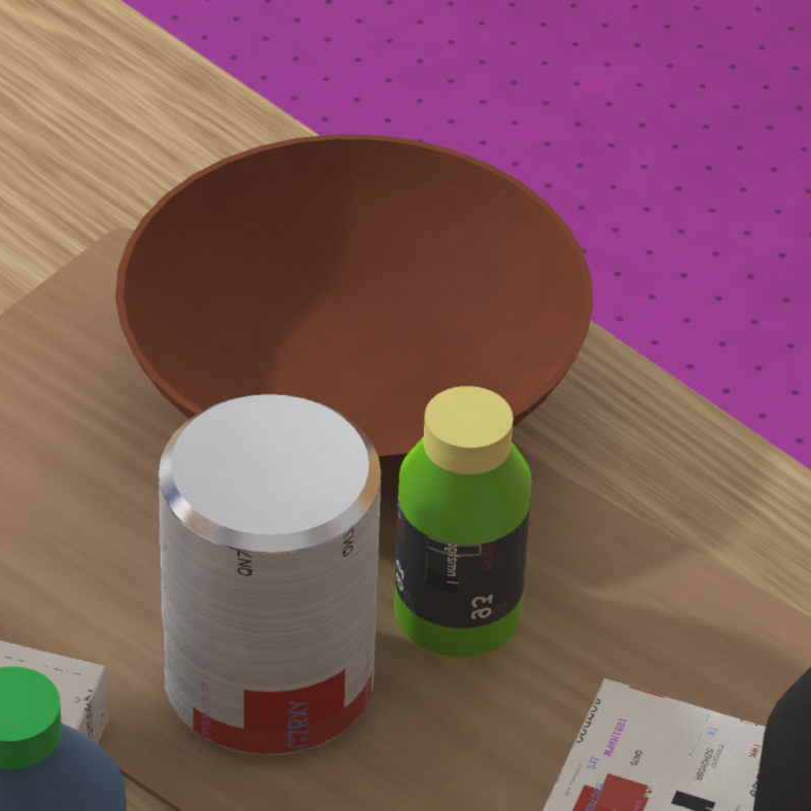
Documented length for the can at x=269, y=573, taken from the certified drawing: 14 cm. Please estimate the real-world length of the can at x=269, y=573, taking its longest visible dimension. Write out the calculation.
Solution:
Actual size = 14.0 cm (given)
There's nothing to calculate: the length is 14.0 cm.
